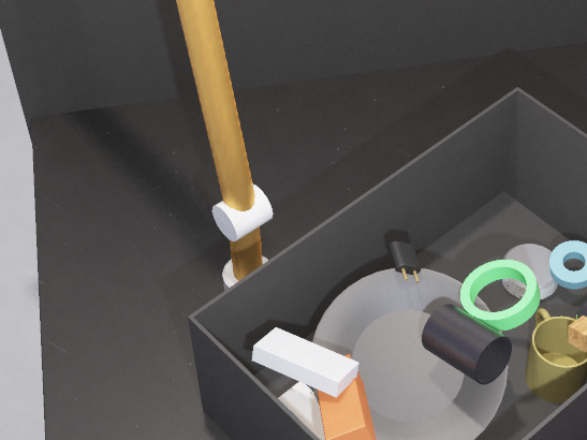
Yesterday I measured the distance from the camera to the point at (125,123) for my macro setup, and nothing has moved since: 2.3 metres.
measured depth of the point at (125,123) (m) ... 2.3
